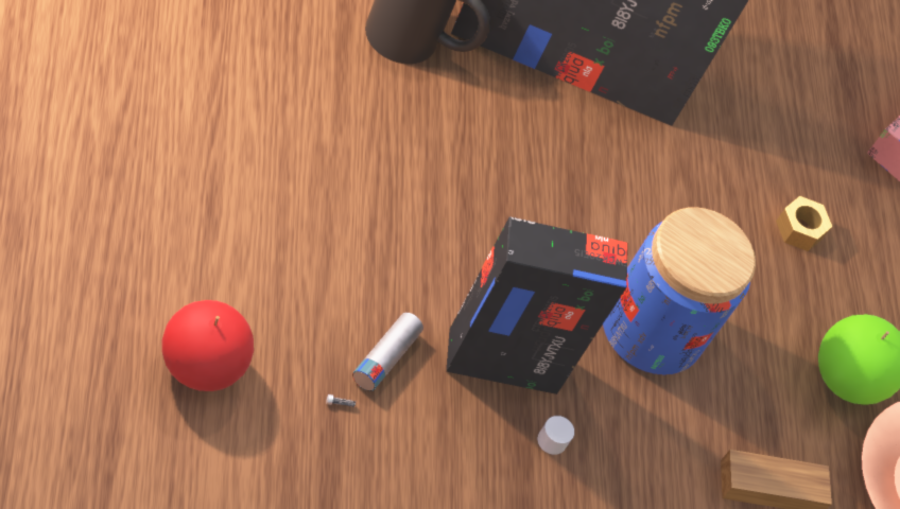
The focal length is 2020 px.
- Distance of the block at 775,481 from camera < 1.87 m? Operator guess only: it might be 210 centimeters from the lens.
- yes
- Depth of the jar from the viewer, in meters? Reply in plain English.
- Maybe 1.54 m.
